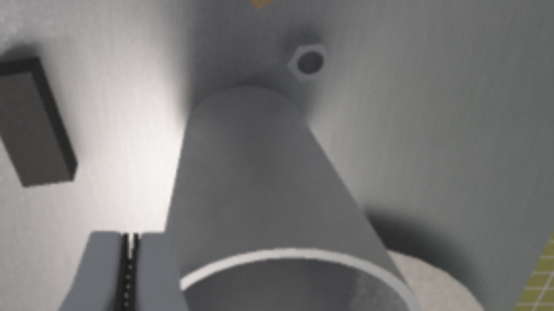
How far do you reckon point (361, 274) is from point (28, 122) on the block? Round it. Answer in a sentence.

Measured in 3D, the distance from point (28, 122) on the block to point (361, 274) is 14 cm.

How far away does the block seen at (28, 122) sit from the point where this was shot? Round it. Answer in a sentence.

The block seen at (28, 122) is at a depth of 19 cm.

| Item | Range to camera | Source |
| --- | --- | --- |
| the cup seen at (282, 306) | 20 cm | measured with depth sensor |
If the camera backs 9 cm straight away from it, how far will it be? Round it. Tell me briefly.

That comes to 29 cm.

